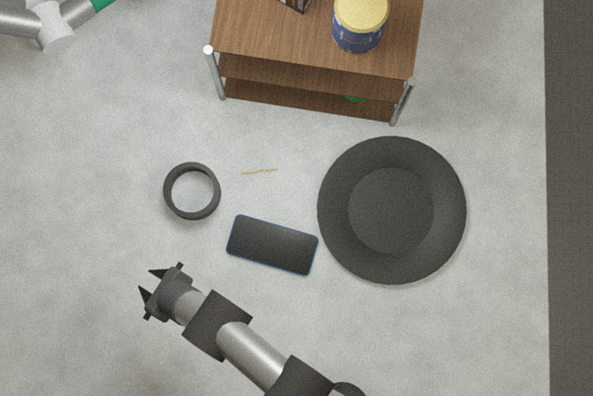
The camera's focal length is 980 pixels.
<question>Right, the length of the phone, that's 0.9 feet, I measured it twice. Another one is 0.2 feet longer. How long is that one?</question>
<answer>1.1 feet</answer>
